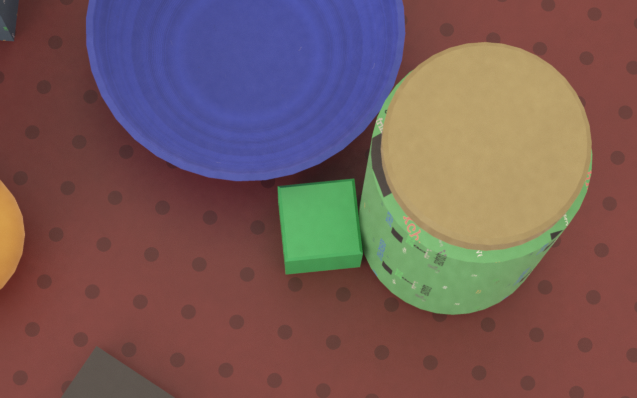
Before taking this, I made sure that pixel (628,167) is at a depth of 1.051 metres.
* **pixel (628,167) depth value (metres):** 1.051
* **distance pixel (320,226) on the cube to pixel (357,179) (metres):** 0.066
